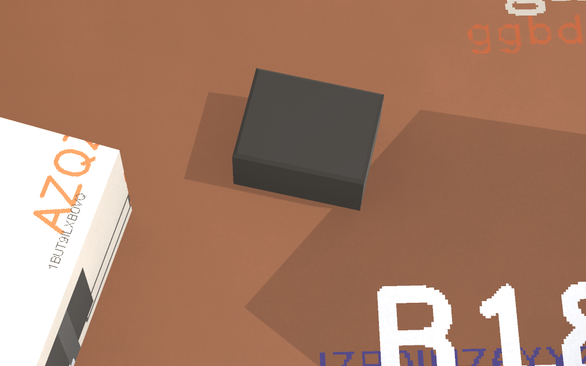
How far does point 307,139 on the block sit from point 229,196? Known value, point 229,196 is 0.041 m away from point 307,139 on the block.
0.041 m
